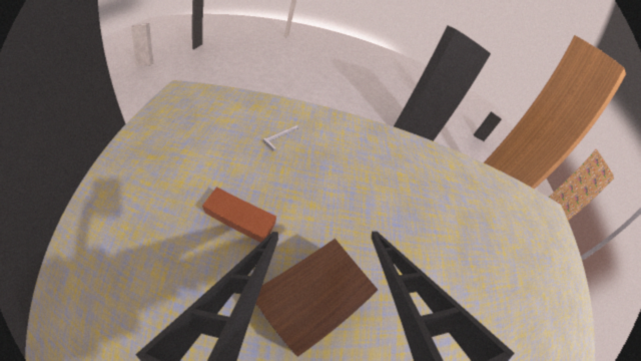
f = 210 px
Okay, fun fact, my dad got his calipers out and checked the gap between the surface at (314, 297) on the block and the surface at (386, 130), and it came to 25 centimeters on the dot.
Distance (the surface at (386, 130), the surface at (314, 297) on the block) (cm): 25
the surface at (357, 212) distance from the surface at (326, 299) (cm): 9.5
